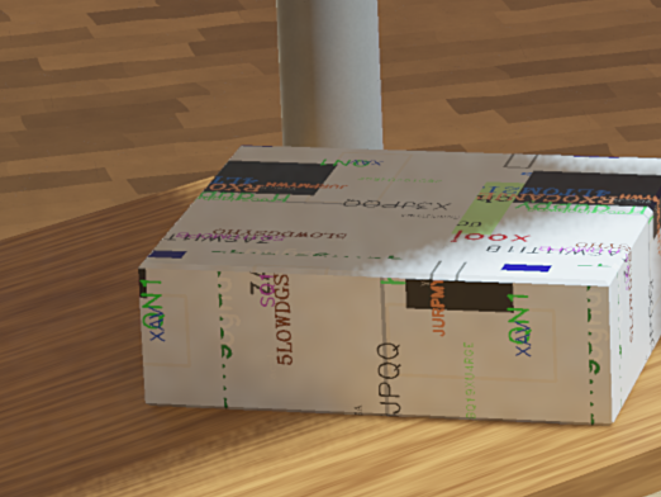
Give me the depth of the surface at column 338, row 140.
Somewhere near 115.3 centimetres.
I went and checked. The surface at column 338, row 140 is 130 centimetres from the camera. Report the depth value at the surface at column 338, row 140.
The depth is 130 centimetres.
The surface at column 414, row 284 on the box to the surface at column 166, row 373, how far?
It comes to 5.8 centimetres.
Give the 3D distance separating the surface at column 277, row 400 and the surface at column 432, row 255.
4.4 centimetres
